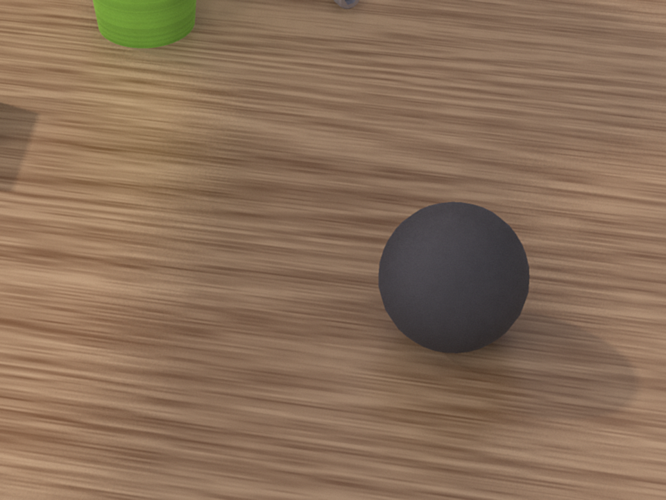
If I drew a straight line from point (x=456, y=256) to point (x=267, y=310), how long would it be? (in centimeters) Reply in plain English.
Close to 9.3 centimetres.
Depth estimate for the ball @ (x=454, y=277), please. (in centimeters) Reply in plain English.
76 centimetres, roughly.
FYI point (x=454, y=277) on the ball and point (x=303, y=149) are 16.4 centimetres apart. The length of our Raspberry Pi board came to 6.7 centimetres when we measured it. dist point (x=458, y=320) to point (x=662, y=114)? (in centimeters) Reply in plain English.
It comes to 20.6 centimetres.
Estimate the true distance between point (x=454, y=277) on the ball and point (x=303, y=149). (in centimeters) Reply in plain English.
16.4 centimetres
